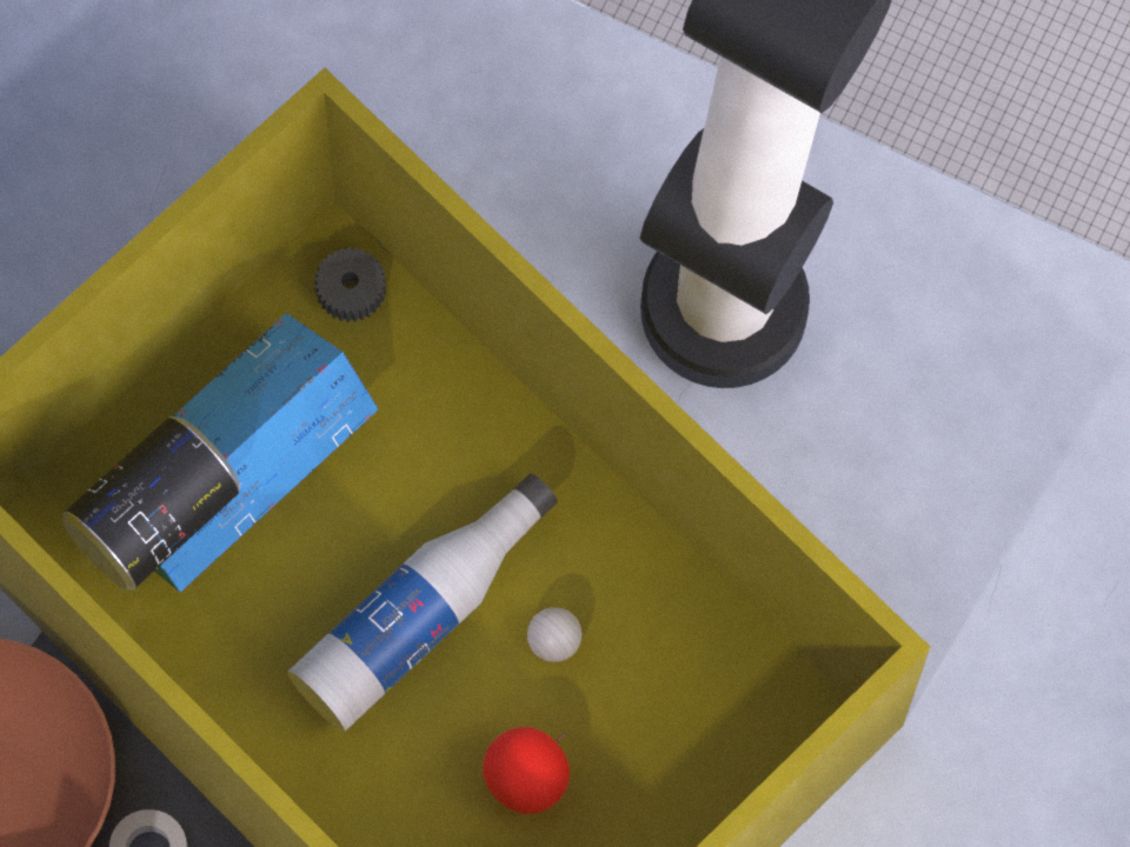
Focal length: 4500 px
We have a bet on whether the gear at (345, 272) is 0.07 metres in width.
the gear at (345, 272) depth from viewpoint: 3.37 metres
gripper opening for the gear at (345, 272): 0.05 metres
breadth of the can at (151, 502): 0.07 metres
